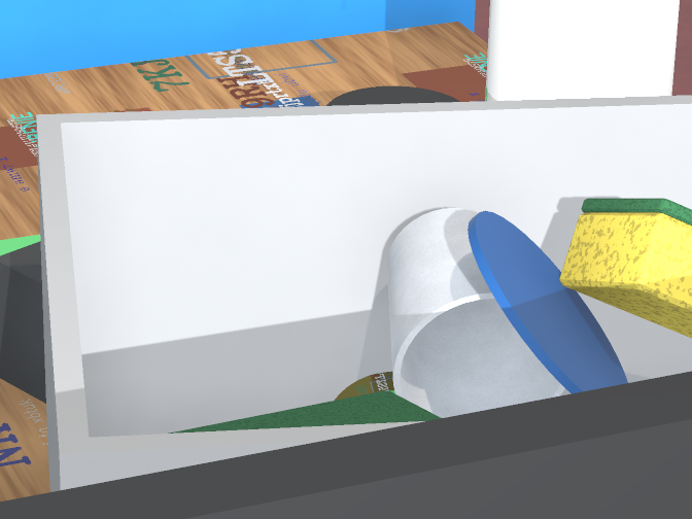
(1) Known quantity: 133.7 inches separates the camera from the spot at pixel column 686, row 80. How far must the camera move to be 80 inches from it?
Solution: 53.7 inches
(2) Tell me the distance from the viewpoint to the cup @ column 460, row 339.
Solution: 45 inches
